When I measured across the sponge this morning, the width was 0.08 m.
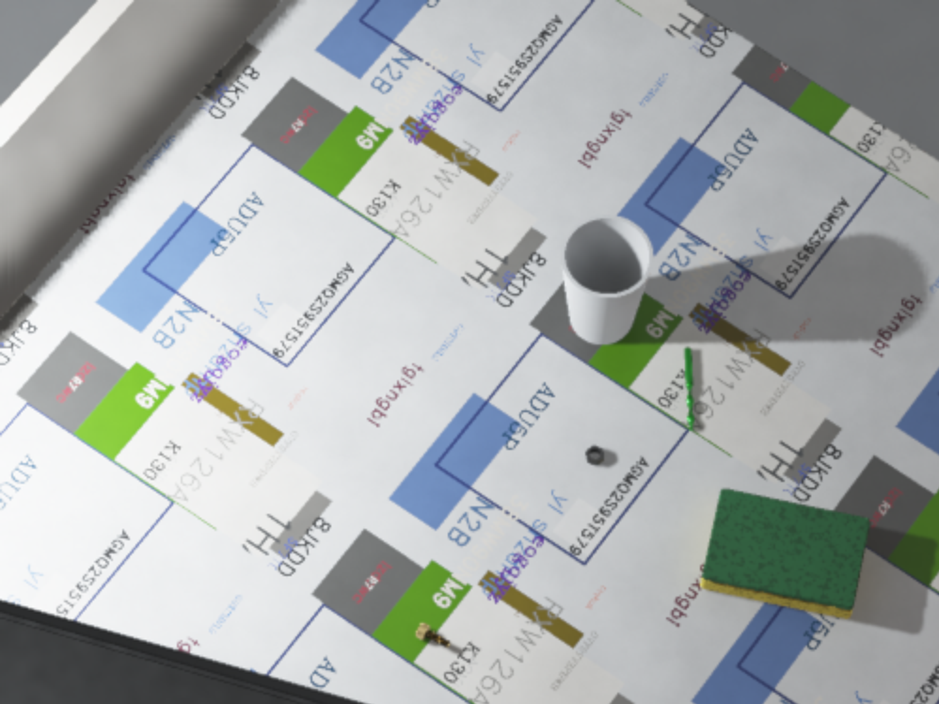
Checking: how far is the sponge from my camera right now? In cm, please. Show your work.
Real size = 8.0 cm (from the question)
Edge pixels: (774, 604), (796, 502)
Apparent size = √((796 - 774)² + (604 - 502)²) = 104 px
Focal length ≈ 3750 px
Depth = focal length × real size / apparent size = 3750 × 8.0 / 104 = 288.5 cm
